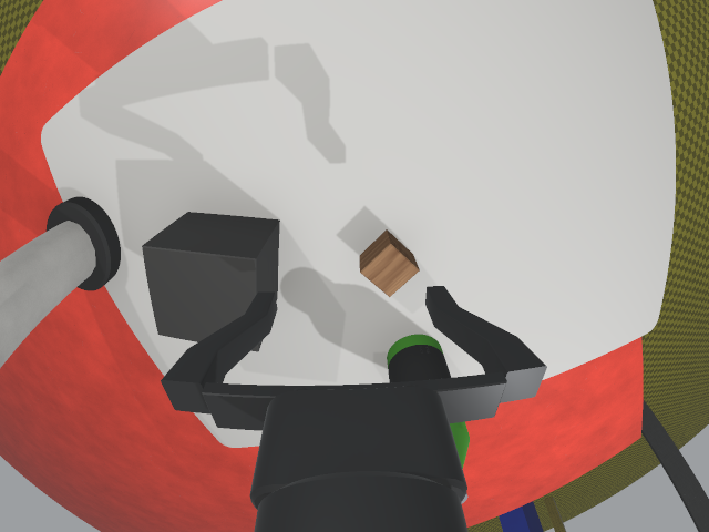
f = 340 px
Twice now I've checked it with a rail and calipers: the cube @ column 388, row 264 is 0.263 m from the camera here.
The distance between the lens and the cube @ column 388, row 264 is 0.263 m.
